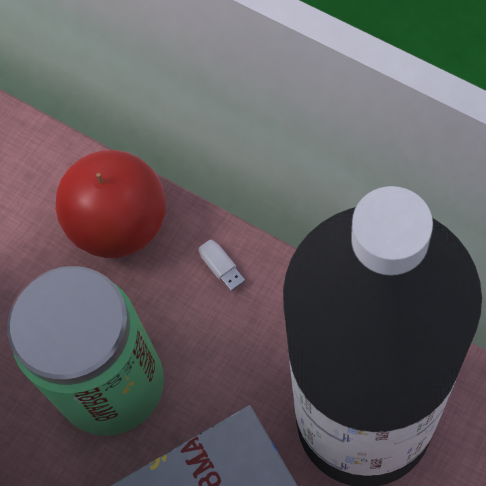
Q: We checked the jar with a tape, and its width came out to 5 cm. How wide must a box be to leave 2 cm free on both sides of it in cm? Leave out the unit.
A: 9
